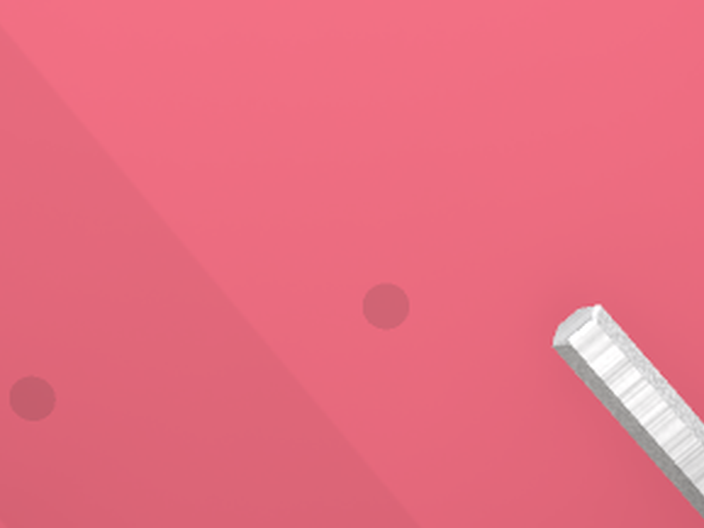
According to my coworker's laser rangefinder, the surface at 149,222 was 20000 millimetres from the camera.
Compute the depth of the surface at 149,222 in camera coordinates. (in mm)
20000 millimetres can't be right. It looks like about 138 millimetres.

